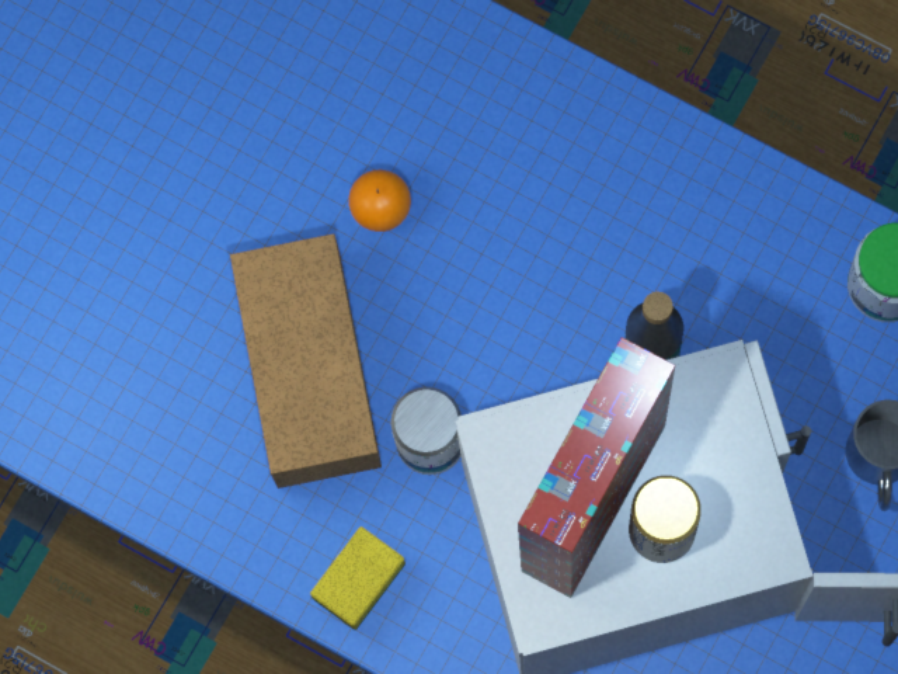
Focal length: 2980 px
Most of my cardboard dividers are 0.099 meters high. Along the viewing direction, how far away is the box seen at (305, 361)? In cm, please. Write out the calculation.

True size ≈ 11.4 cm
Endpoints: (252, 371), (358, 350)
Size in the image = √((358 - 252)² + (371 - 350)²) = 108 px
Distance = focal length × true size / size in the image = 2980 × 11.4 / 108 = 314.6 cm
